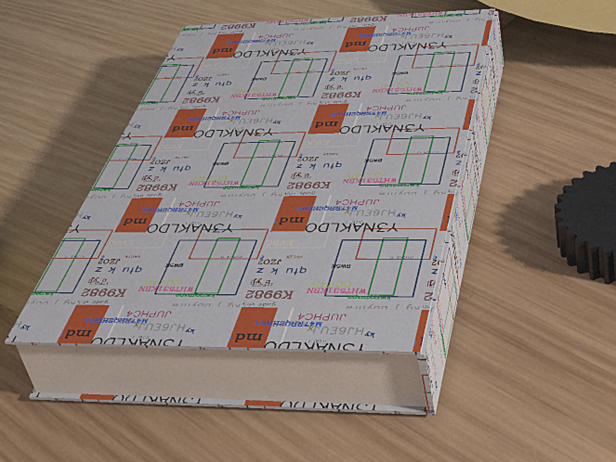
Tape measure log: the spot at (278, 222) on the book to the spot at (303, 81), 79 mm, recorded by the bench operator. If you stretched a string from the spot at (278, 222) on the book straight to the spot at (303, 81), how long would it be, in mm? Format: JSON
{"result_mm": 79}
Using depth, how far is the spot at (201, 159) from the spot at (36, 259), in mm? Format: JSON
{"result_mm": 67}
